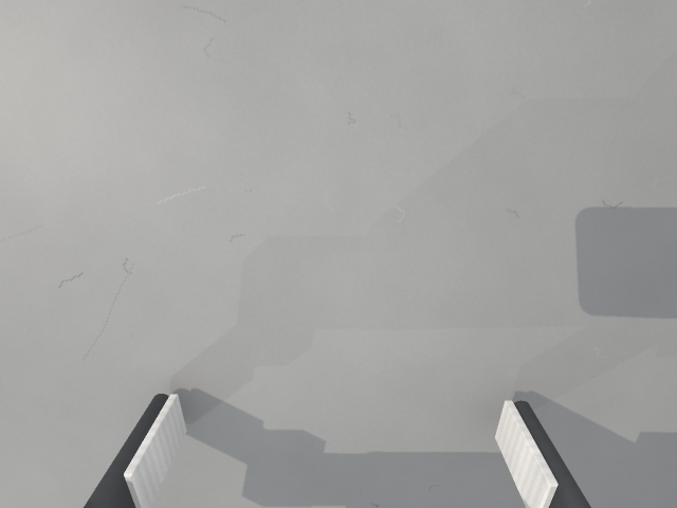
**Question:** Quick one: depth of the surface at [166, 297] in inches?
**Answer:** About 4.2 in.

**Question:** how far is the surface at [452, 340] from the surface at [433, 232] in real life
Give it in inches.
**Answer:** About 1.4 in.

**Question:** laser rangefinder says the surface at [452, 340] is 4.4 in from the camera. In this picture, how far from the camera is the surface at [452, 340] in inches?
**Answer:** 4.4 in.

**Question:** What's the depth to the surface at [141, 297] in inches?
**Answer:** About 4.2 in.

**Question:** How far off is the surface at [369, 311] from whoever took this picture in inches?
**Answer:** About 4.3 in.

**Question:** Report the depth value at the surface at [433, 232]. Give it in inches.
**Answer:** About 4.1 in.

